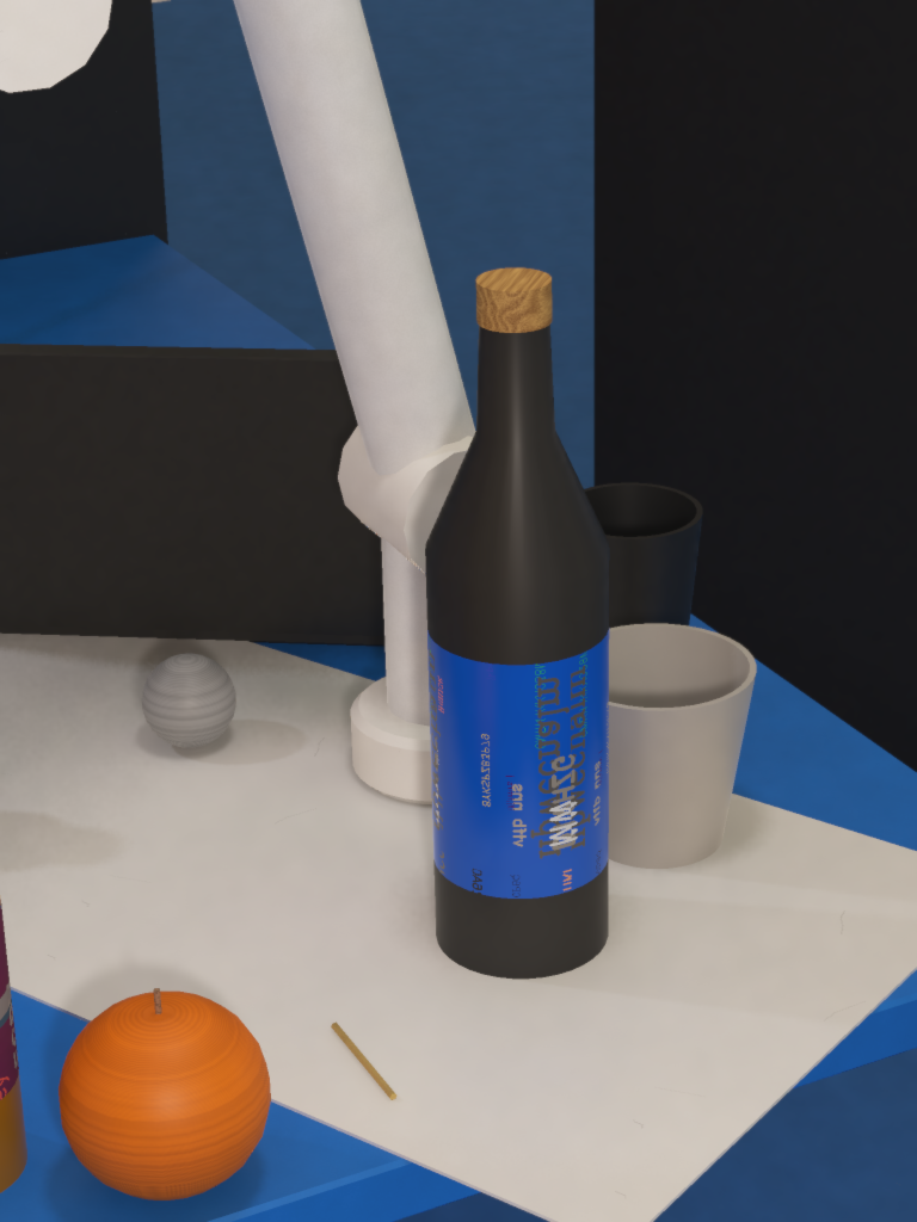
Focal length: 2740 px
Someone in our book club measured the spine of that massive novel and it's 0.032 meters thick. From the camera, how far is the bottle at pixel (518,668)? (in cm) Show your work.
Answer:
Actual span ≈ 7.4 cm
Edge pixels: (428, 622), (608, 622)
Span in the image = 608 - 428 = 180 px
Depth = focal length · actual span / span in the image = 2740 · 7.4 / 180 = 112.6 cm
